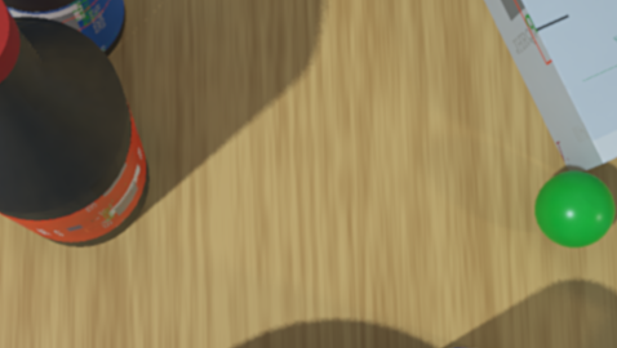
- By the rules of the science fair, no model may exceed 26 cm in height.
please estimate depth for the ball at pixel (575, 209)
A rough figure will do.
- Roughly 55 cm from the viewpoint.
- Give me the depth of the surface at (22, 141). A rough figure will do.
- 34 cm, roughly.
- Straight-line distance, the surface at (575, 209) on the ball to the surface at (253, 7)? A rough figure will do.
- I get 21 cm.
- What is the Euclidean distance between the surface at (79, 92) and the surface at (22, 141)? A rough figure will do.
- 3 cm
